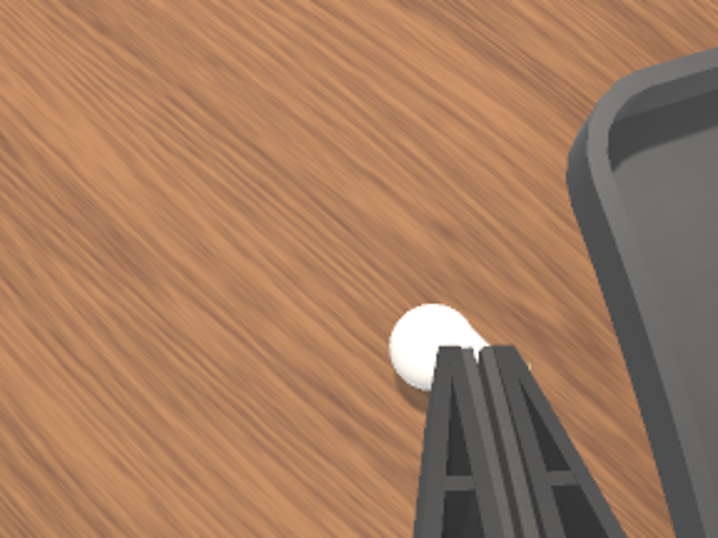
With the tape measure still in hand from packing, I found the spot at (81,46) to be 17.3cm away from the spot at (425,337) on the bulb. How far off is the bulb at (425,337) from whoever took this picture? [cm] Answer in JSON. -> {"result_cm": 22.4}
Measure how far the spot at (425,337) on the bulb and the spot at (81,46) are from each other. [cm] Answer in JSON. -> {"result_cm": 17.3}
